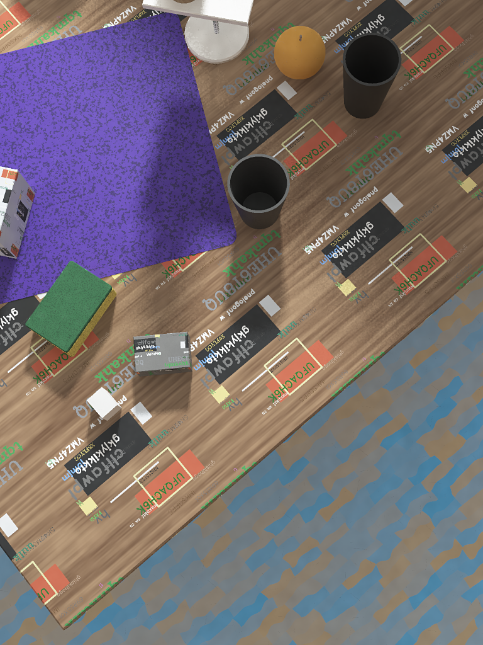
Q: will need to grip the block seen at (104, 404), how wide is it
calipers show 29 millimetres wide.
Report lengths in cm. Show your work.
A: Physical size: about 2.9 cm (your figure)
Answer: 2.9 cm
